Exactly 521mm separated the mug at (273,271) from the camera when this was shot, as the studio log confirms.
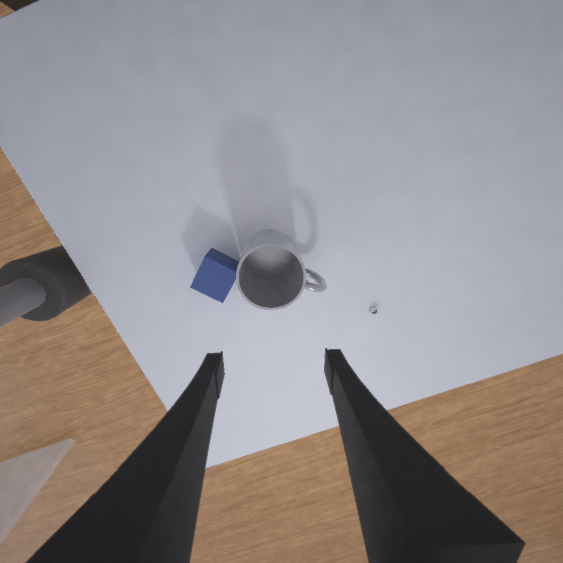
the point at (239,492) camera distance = 2254mm
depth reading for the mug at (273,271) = 521mm
